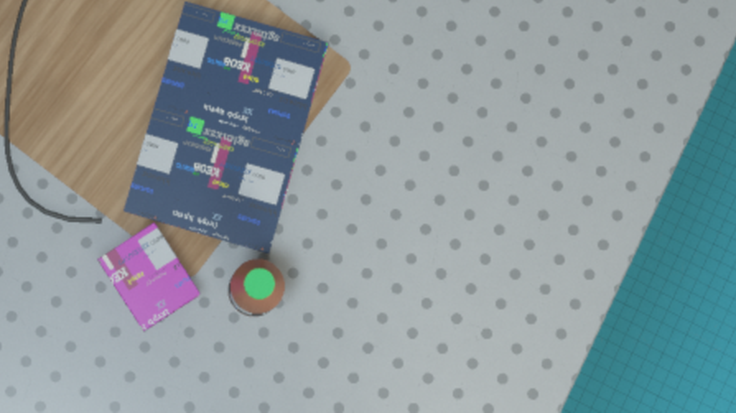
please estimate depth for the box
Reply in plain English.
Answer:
Roughly 2.47 meters from the viewpoint.
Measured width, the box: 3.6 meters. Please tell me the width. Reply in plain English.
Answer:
3.6 meters can't be right. It looks like about 0.07 meters.
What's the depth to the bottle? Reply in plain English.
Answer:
Depth: 2.38 meters.
